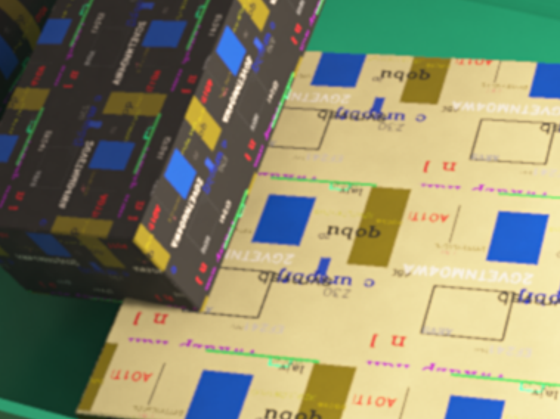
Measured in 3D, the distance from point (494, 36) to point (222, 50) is 10 inches.
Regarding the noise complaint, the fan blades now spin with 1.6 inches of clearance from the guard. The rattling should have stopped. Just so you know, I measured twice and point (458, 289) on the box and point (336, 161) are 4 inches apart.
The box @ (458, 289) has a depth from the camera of 32 inches.
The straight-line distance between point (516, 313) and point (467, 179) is 3 inches.
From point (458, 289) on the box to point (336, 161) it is 4 inches.
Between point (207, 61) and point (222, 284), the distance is 4 inches.
